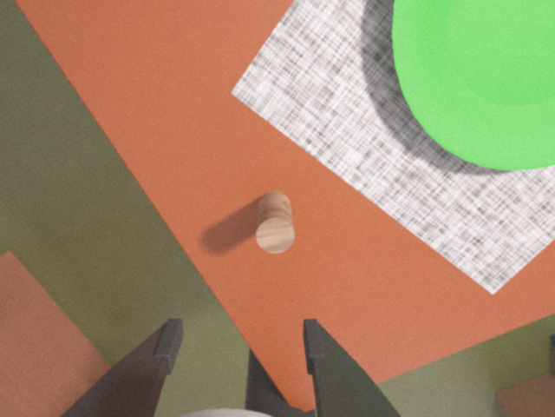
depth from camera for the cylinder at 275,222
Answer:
10.7 in.
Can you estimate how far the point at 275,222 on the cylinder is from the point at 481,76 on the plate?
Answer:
8.1 in.
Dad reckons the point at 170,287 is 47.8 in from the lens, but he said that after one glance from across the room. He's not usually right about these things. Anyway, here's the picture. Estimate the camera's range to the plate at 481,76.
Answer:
11.8 in.
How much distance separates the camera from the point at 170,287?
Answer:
51.2 in.
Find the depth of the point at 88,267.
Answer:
49.8 in.
